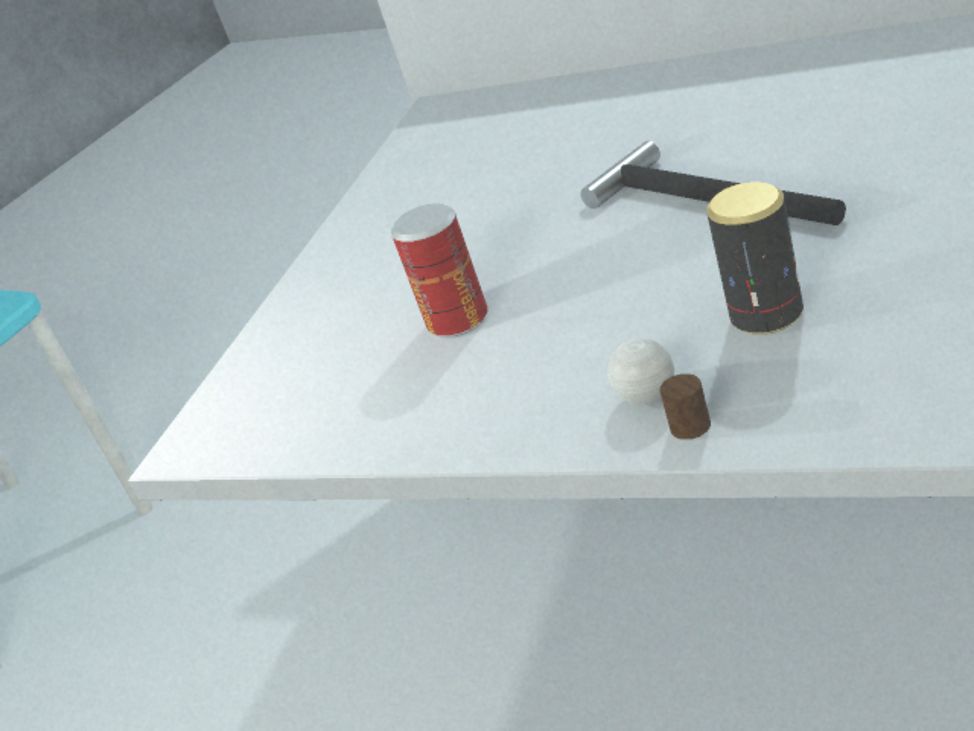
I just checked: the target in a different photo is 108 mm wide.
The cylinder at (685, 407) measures 33 mm across.
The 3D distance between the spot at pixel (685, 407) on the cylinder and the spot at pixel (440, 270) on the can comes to 319 mm.
